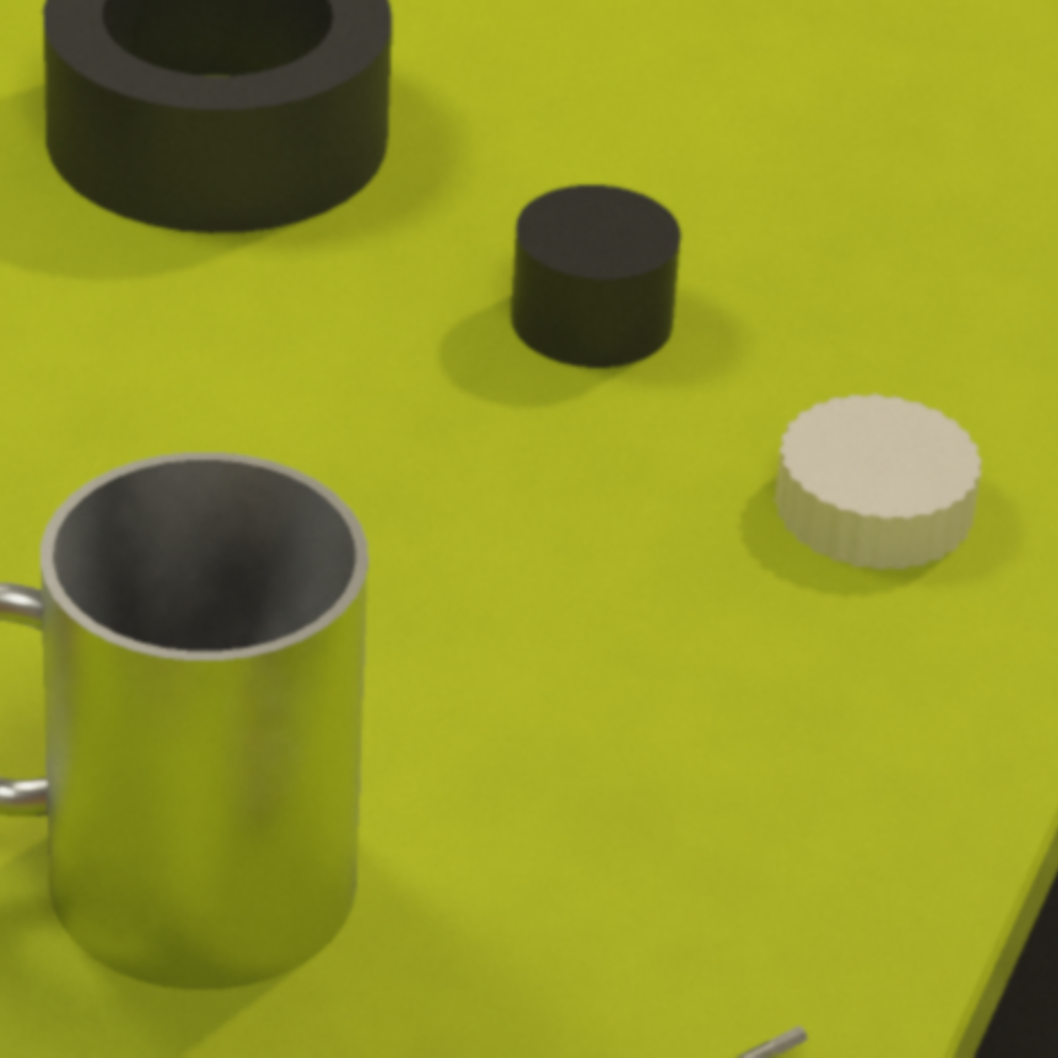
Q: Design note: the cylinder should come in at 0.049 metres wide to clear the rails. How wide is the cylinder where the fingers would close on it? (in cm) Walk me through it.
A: Depth ≈ 125.5 cm
Edges: (512, 271), (676, 281)
Size in the image = sqrt((676 - 512)^2 + (281 - 271)^2) = 164 px
Focal length ≈ 4050 px
True size = depth * size in the image / focal length = 125.5 * 164 / 4050 = 5.1 cm
